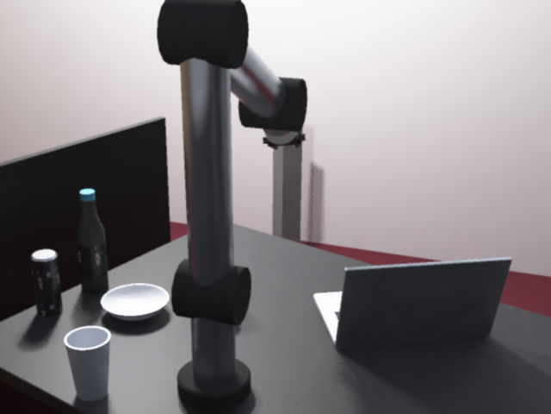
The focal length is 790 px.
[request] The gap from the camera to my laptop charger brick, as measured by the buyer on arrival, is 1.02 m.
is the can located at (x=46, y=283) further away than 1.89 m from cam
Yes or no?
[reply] no
